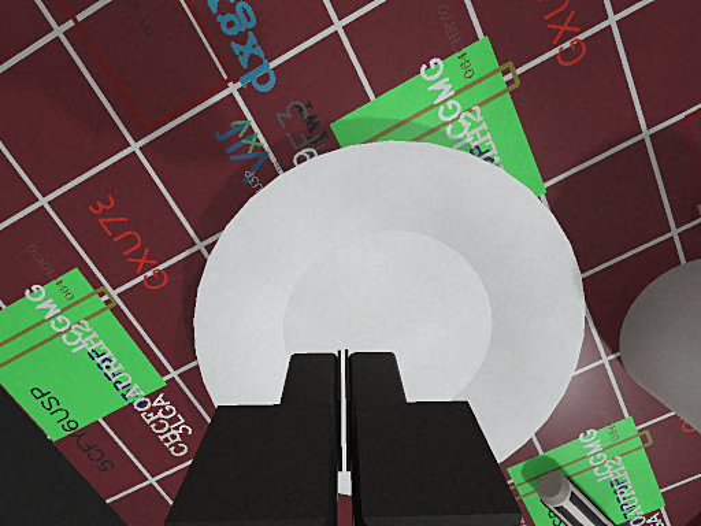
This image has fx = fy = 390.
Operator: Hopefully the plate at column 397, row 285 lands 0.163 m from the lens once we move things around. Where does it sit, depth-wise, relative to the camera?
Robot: 0.207 m
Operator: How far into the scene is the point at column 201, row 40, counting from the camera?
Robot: 0.176 m
